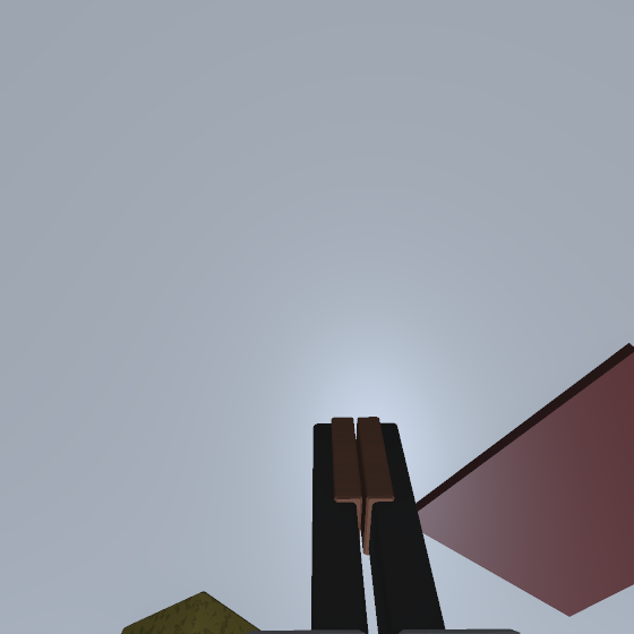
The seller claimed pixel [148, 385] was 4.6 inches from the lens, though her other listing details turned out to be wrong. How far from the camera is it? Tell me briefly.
Approximately 5.7 inches.
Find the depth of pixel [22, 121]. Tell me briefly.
Depth: 4.2 inches.
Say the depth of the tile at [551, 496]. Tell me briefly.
About 6.2 inches.
